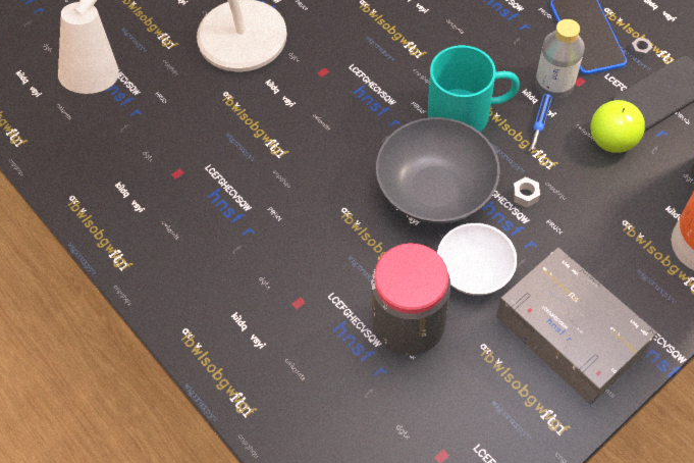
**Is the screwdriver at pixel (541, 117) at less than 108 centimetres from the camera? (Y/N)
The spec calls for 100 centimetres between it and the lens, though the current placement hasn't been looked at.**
N.

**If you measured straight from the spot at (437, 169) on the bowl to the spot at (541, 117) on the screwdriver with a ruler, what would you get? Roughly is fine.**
16 centimetres.

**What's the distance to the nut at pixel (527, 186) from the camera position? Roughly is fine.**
125 centimetres.

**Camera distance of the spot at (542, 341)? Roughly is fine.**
110 centimetres.

